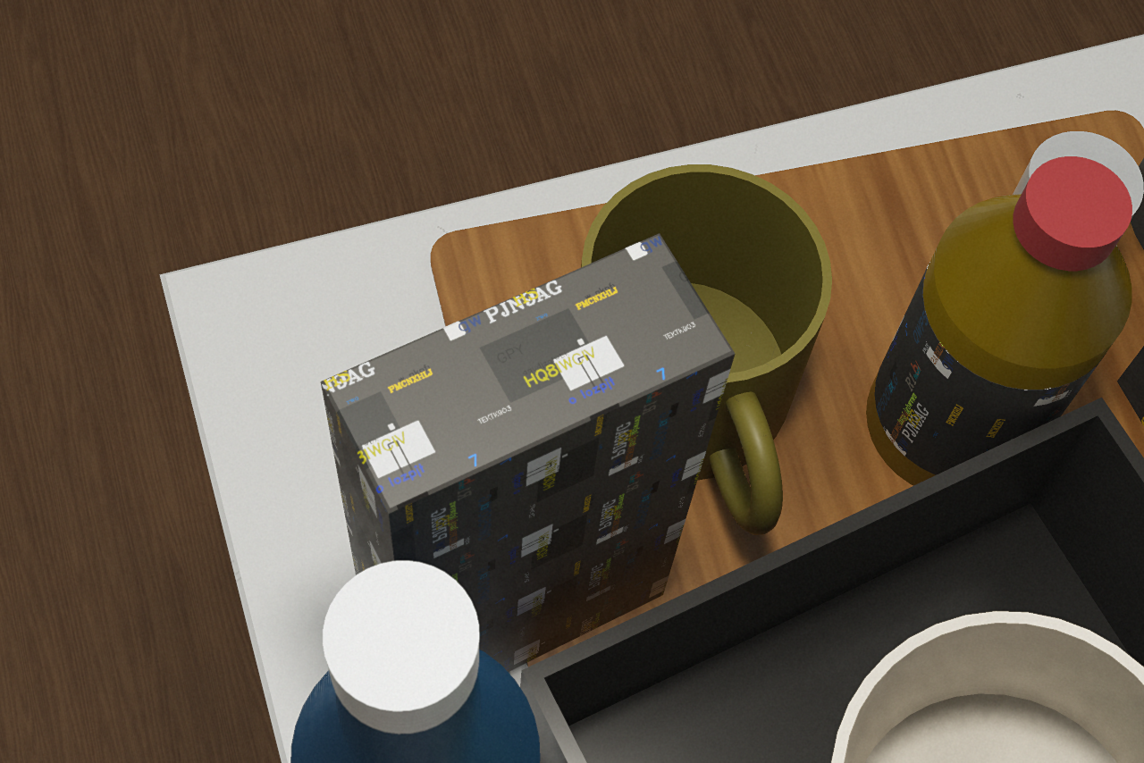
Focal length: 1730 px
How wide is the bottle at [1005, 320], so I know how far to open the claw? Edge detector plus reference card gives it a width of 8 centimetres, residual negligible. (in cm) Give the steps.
Real size = 8.0 cm (as stated)
Answer: 8.0 cm
